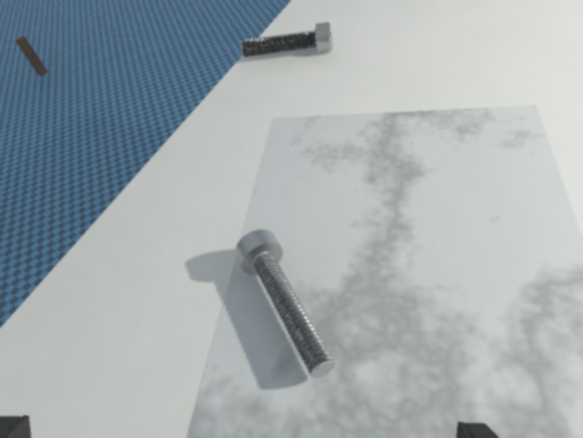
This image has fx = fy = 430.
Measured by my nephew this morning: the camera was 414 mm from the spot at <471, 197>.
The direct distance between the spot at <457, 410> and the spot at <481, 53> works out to 460 mm.
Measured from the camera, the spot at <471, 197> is 414 mm away.
